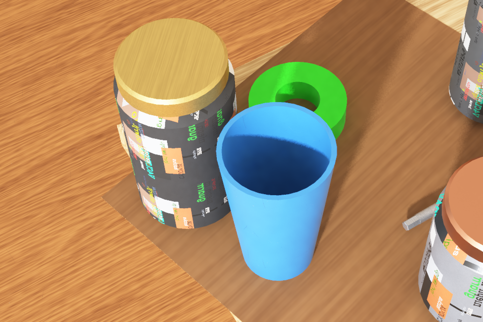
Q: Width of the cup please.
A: 0.062 metres
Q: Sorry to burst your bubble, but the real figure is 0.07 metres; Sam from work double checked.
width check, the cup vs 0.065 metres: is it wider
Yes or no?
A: yes
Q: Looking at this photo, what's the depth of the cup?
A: 0.626 metres
